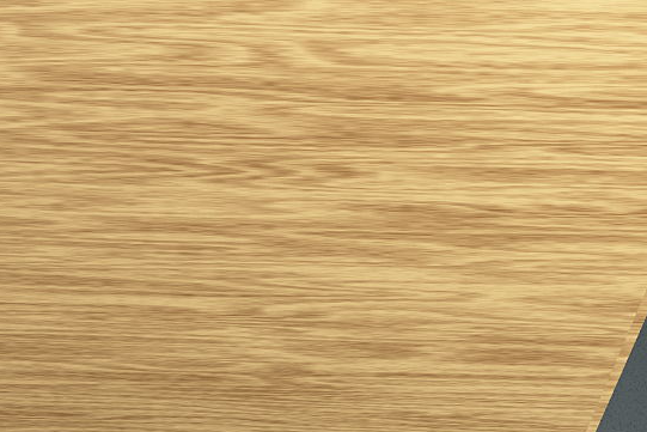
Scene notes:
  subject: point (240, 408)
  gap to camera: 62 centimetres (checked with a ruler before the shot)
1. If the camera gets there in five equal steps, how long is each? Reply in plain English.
Going by the figure you gave, it's 12.4 centimetres.
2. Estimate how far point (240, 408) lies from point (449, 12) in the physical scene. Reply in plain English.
31.4 centimetres
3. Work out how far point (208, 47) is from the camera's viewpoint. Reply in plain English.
The camera is 42.8 centimetres from point (208, 47).
